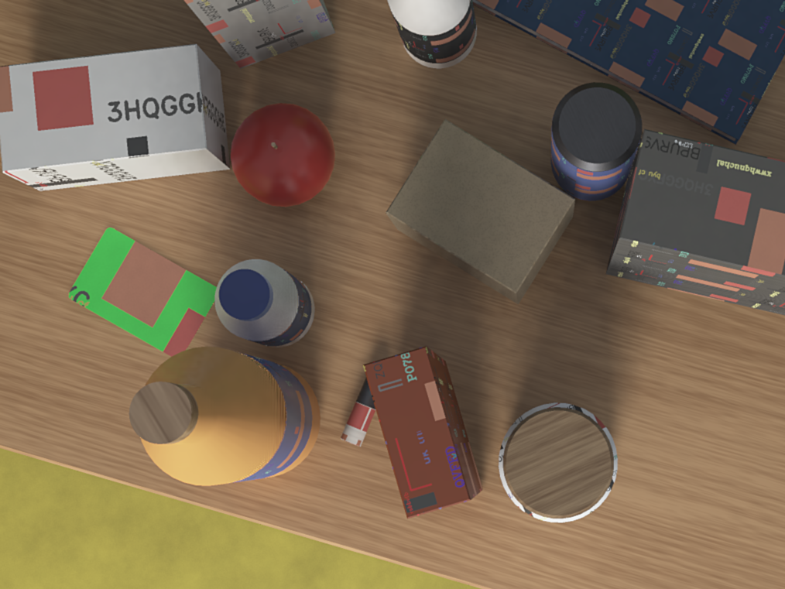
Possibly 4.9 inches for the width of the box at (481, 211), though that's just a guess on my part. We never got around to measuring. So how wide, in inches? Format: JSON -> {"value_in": 3.8}
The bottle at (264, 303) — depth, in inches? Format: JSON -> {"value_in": 39.8}
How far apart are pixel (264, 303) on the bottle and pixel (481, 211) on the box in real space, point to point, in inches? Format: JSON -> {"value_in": 5.6}
